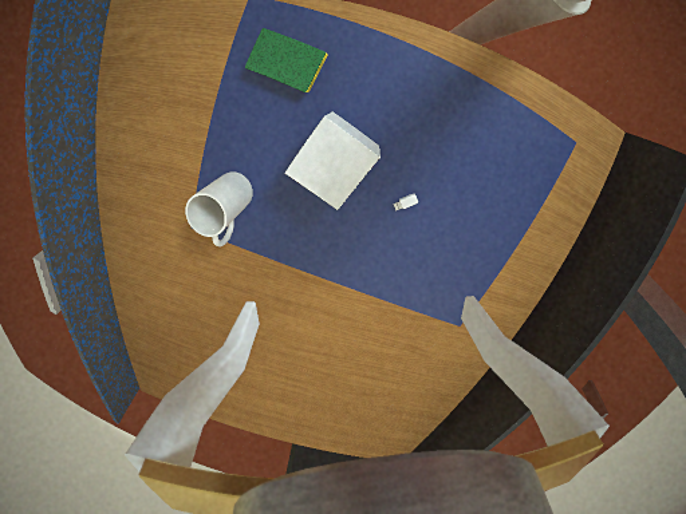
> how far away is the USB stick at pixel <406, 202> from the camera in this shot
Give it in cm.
Approximately 49.2 centimeters
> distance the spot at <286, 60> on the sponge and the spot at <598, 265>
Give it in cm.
Approximately 63 centimeters
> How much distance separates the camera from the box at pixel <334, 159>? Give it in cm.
Approximately 39.1 centimeters
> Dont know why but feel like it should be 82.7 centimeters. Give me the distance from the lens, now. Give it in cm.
Approximately 39.1 centimeters
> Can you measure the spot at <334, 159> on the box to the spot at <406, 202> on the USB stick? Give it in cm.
Approximately 15.6 centimeters
